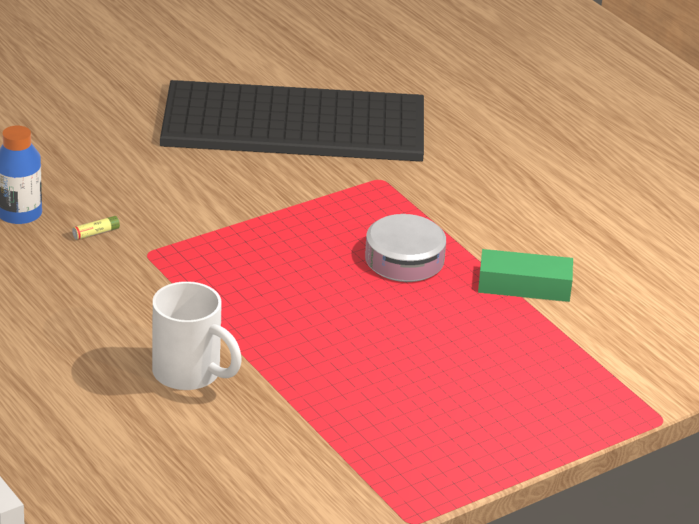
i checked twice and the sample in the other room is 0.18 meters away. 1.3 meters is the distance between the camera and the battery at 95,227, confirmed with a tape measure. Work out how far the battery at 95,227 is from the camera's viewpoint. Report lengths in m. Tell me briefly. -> The distance from the camera to the battery at 95,227 is 1.3 meters.
